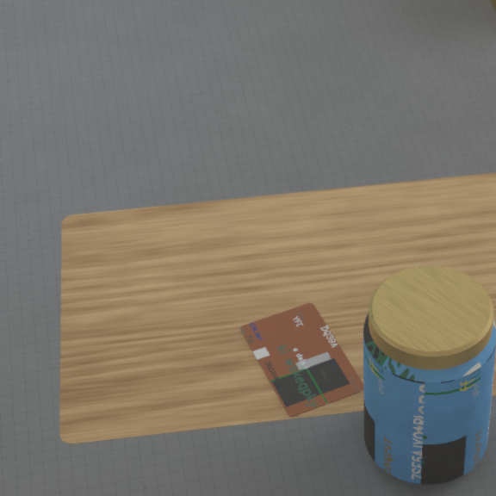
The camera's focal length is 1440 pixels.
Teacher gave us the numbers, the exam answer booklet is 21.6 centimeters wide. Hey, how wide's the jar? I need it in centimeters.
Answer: Roughly 7.4 centimeters
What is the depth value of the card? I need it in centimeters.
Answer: Roughly 94.3 centimeters
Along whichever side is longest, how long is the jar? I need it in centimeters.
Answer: Roughly 13.3 centimeters
